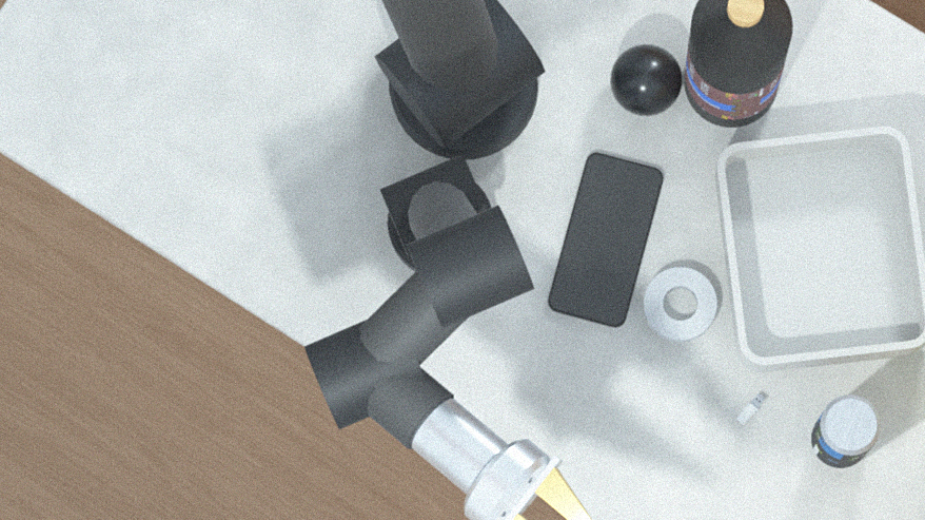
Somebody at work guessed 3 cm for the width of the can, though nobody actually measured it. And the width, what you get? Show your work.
Distance: about 286.8 cm
Opposite edges: (820, 415), (870, 448)
Apparent size = sqrt((870 - 820)^2 + (448 - 415)^2) = 60 px
Focal length: about 3300 px
Real size = distance * apparent size / focal length = 286.8 * 60 / 3300 = 5.2 cm
